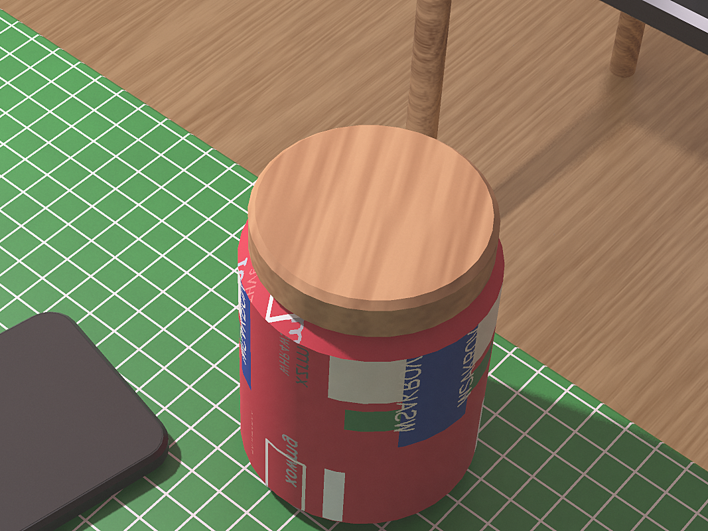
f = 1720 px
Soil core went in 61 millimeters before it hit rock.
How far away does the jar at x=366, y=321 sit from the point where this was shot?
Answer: About 458 millimeters.
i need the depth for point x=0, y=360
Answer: About 560 millimeters.
